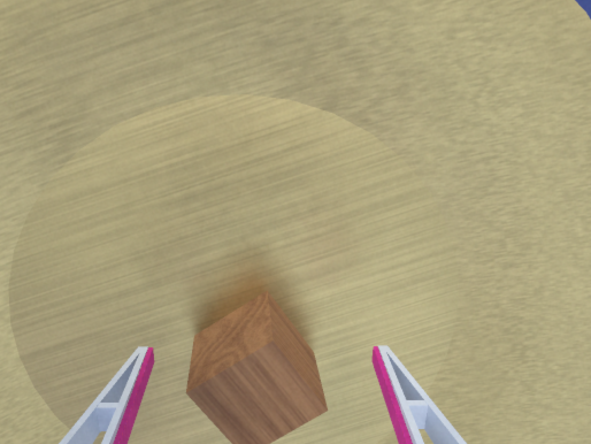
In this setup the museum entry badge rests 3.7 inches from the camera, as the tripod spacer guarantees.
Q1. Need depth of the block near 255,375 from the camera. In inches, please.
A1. 5.6 inches

